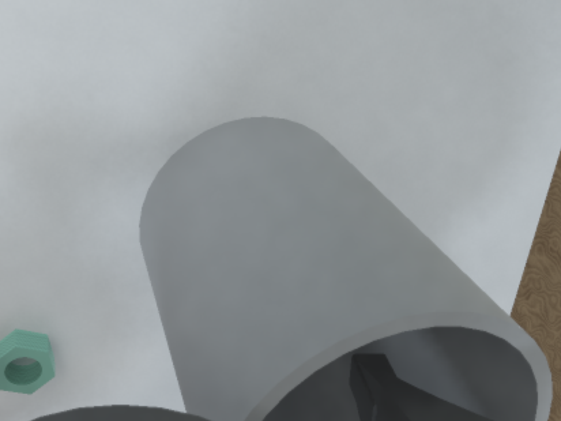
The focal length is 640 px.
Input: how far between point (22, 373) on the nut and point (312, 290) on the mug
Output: 11.6cm
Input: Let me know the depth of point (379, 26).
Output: 17.4cm
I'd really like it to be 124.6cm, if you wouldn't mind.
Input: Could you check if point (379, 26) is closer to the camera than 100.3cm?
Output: yes
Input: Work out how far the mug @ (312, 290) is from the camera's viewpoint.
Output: 10.9cm
